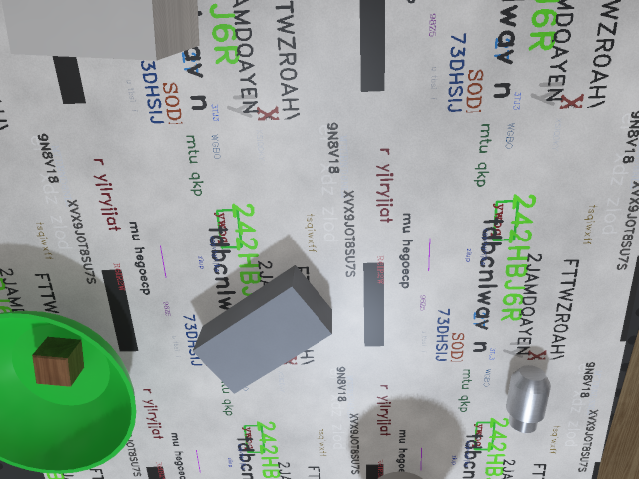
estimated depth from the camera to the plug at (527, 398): 35.1 cm
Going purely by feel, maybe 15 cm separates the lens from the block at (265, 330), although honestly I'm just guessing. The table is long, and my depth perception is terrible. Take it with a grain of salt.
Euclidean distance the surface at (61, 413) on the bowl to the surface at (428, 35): 34.5 cm
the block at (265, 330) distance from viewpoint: 33 cm
